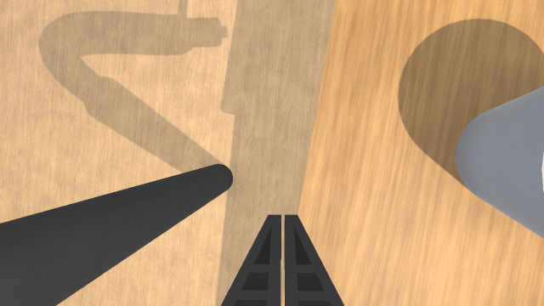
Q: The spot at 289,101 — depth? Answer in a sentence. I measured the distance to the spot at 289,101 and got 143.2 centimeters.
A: In camera coordinates, the spot at 289,101 has a depth of 143.2 centimeters.
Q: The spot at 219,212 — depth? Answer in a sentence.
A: Relative to the camera, the spot at 219,212 sits at a depth of 147 centimeters.
